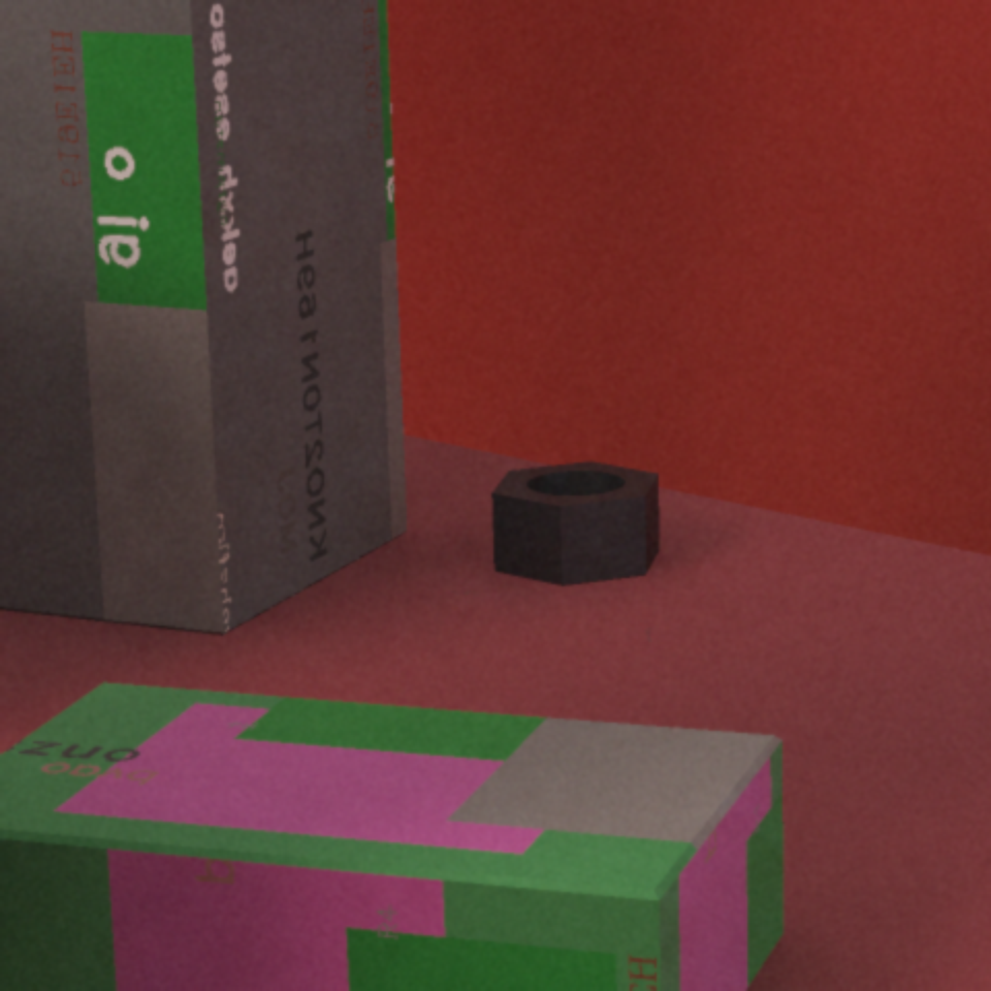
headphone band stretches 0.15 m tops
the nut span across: 0.03 m
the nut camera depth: 0.54 m
